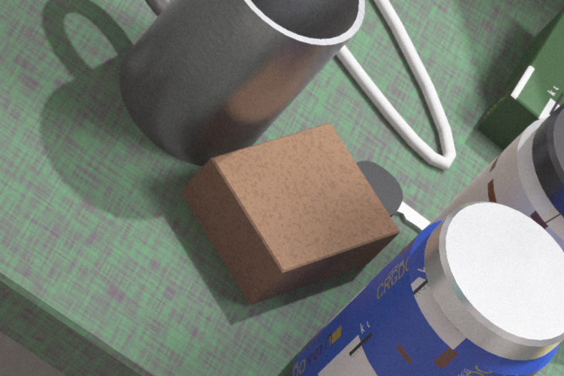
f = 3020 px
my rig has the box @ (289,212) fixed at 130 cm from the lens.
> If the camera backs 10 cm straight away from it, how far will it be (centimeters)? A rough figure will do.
140 cm
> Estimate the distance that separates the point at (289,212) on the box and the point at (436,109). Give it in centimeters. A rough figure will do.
15 cm
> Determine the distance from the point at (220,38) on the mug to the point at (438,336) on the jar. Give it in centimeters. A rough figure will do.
17 cm
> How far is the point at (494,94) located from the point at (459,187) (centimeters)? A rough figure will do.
7 cm
